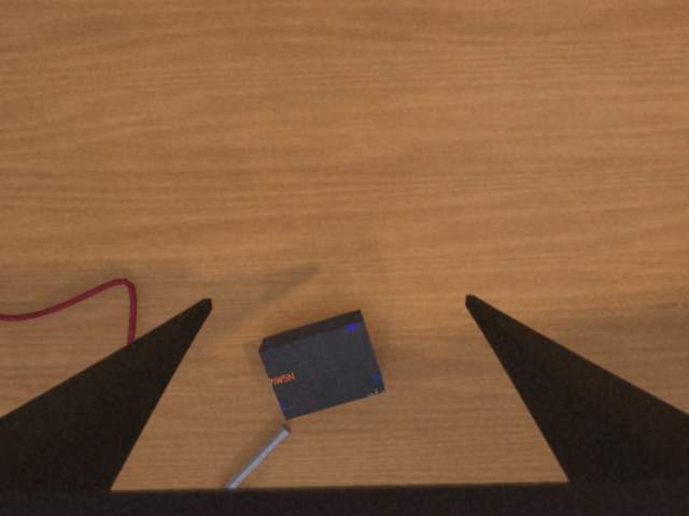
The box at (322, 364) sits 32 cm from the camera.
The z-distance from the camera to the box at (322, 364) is 32 cm.
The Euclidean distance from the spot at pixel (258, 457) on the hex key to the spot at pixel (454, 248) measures 25.3 cm.
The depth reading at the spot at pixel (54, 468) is 9.1 cm.
